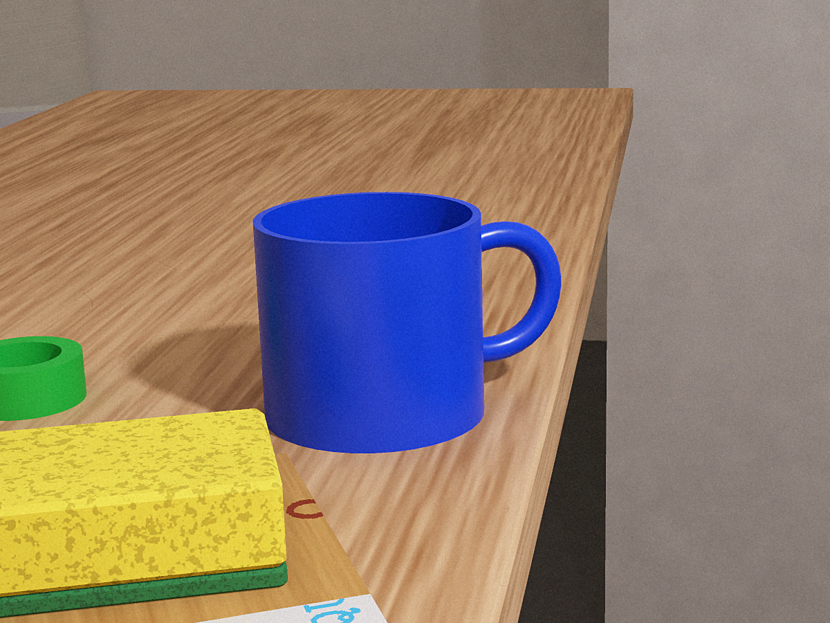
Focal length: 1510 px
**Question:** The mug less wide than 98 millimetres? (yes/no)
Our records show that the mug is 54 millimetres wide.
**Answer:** Yes

